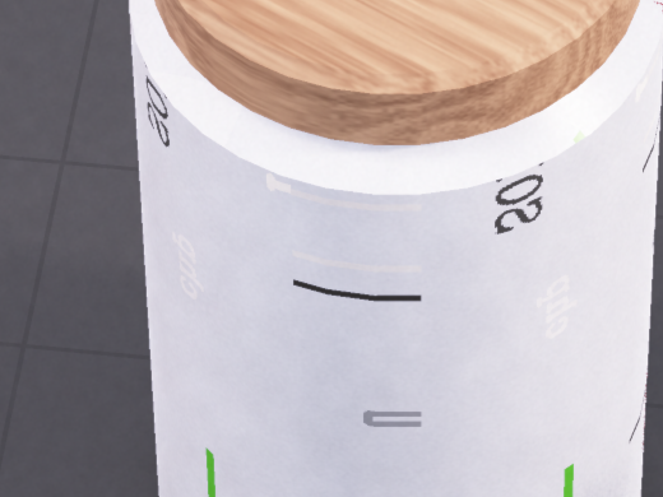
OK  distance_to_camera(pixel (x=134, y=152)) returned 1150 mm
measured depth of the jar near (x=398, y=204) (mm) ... 938
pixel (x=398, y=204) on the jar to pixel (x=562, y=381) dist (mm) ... 70
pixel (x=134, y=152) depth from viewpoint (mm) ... 1150
